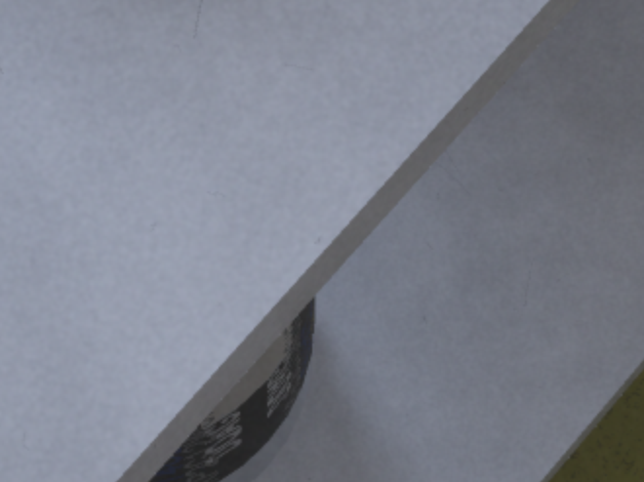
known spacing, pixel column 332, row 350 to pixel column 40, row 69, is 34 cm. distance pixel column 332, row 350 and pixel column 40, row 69 34 cm.
